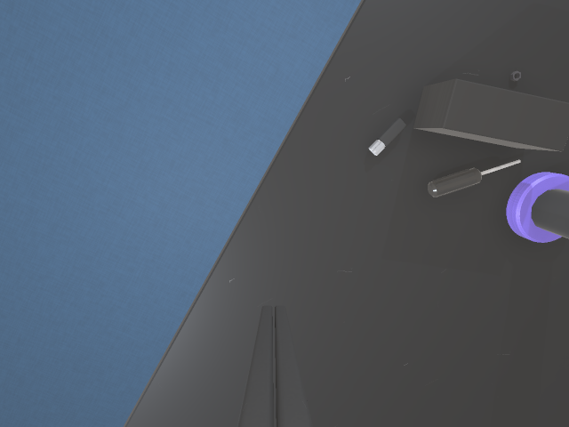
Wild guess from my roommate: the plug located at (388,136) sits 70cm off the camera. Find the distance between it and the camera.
The plug located at (388,136) sits about 40.1cm away.

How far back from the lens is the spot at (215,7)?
114cm from the camera.

